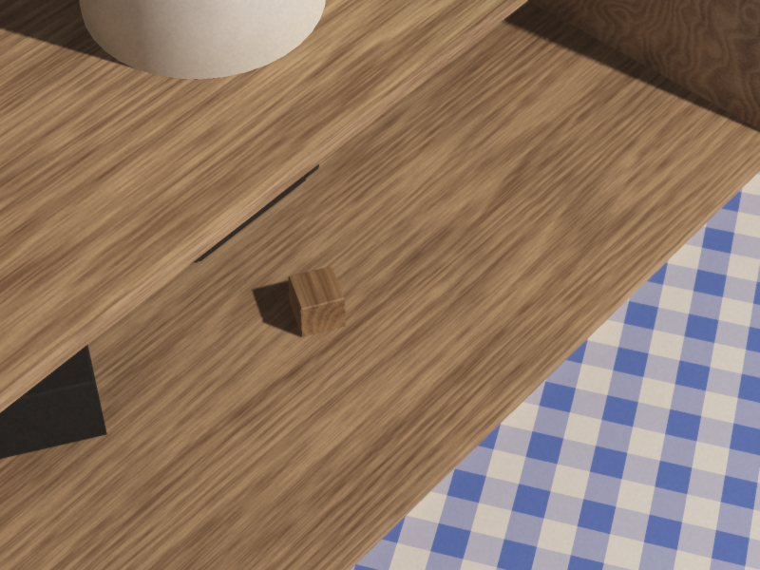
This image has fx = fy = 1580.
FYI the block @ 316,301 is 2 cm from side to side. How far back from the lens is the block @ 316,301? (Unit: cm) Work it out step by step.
True size = 2.0 cm, as given
Endpoints: (292, 307), (342, 294)
Size in pixels = √((342 − 292)² + (307 − 294)²) = 52 px
Depth = focal length × true size ÷ size in pixels = 1580 × 2.0 ÷ 52 = 60.8 cm
